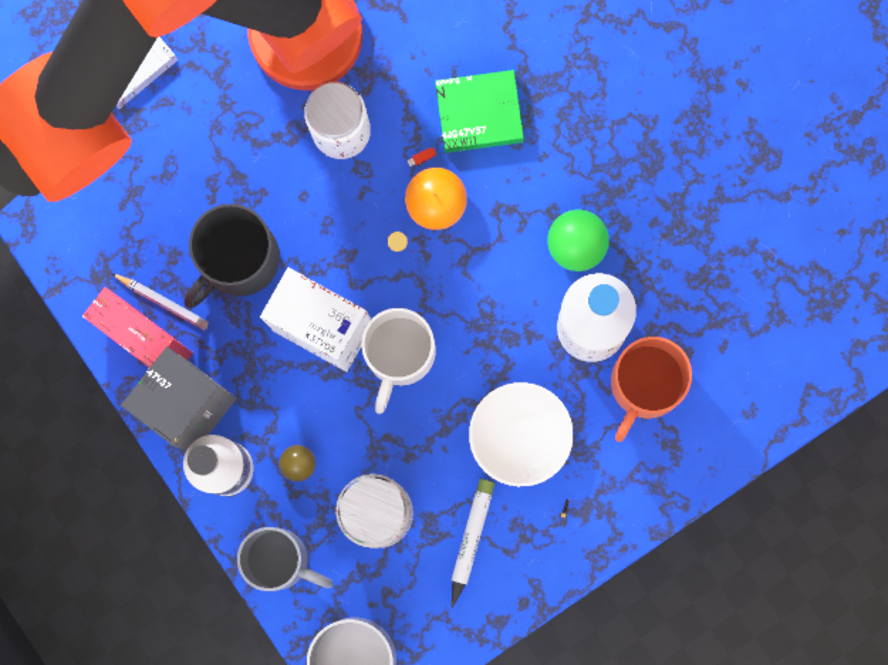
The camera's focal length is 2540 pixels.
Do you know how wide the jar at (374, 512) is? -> 0.08 m
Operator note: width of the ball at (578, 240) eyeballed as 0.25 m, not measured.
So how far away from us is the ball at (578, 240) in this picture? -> 2.73 m
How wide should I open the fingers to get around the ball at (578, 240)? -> 0.06 m
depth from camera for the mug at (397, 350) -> 2.78 m
